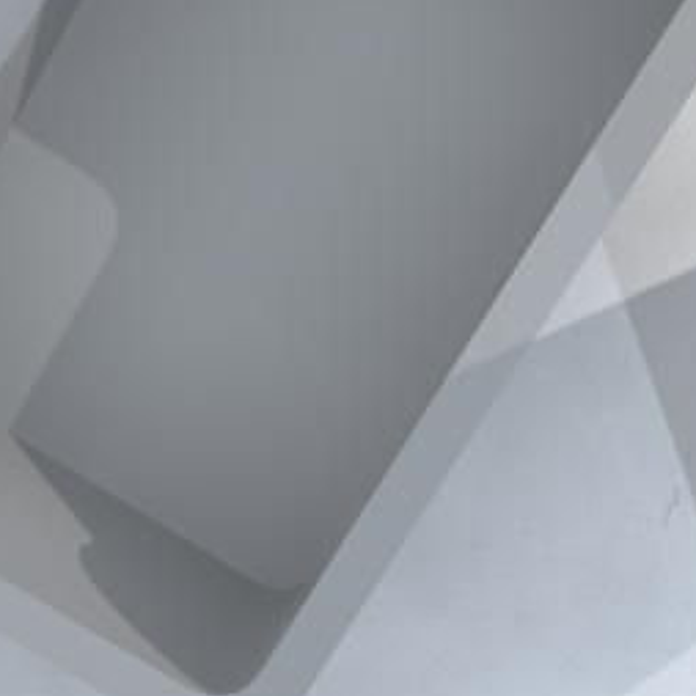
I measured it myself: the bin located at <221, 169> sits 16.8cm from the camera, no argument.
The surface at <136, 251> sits 17cm from the camera.
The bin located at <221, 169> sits 16.8cm from the camera.
